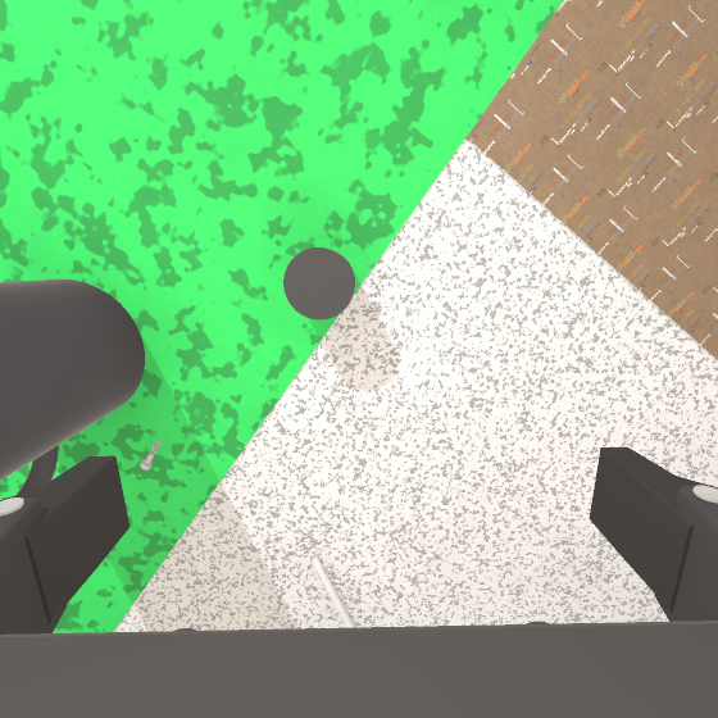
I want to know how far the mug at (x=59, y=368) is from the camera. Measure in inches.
6
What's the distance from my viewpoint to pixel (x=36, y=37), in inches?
7
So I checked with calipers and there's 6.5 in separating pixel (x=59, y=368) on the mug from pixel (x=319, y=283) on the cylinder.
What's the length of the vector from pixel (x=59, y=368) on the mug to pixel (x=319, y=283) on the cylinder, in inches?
6.5
